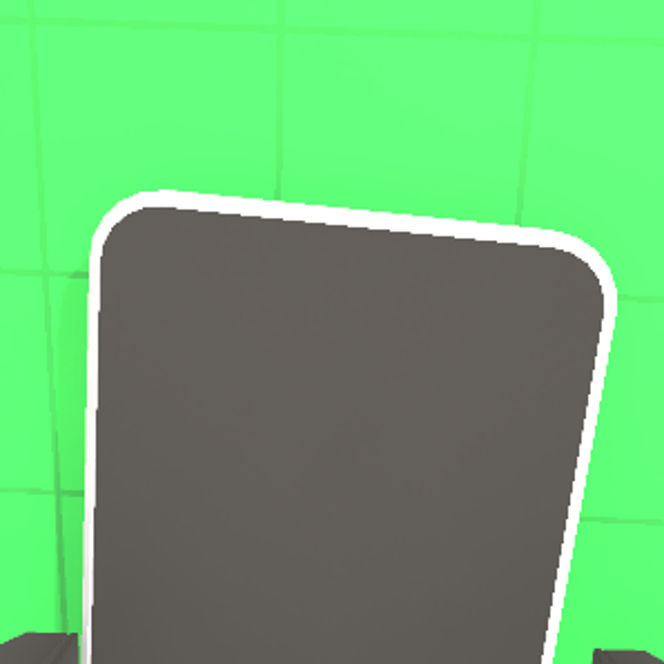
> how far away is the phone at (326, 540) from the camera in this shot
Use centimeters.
12cm.
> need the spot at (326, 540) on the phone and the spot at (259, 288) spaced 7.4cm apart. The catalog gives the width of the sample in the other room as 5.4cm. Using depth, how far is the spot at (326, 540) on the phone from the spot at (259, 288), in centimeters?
3.7cm.
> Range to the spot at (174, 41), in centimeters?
11.8cm.
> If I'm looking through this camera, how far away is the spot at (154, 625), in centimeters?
12.3cm.
